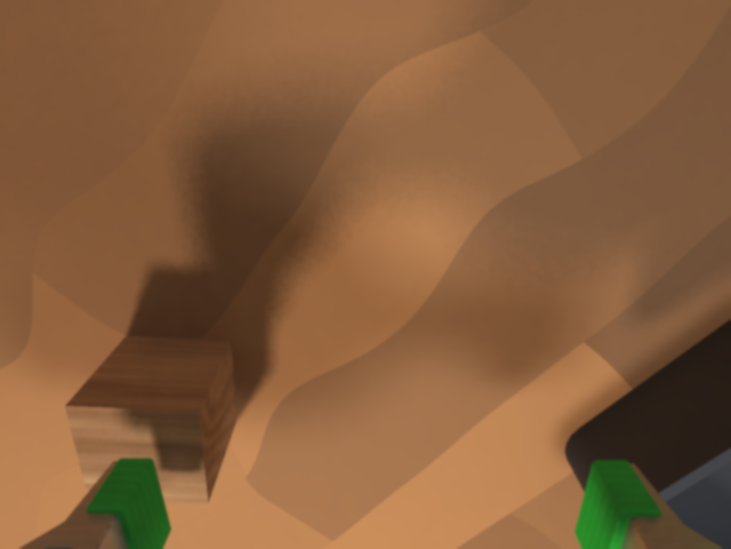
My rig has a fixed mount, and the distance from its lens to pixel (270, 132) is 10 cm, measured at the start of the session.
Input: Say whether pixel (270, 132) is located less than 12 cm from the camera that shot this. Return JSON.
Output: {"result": true}
